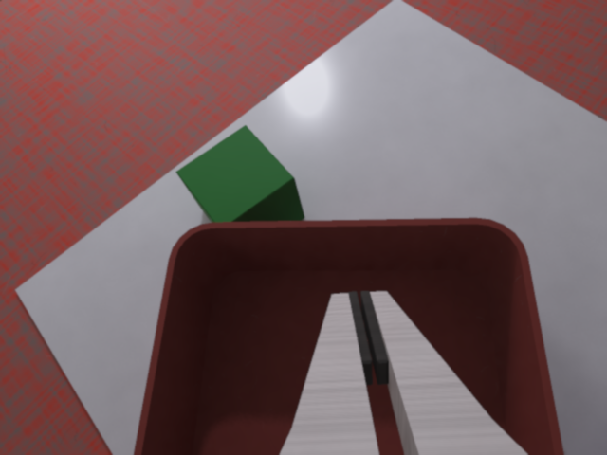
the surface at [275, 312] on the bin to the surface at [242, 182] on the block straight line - 7.2 cm.
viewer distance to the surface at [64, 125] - 33.3 cm.
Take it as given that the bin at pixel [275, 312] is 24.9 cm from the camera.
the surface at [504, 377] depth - 21.2 cm.
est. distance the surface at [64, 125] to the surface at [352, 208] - 22.3 cm.
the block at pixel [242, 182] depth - 23.6 cm.
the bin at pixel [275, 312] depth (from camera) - 24.9 cm.
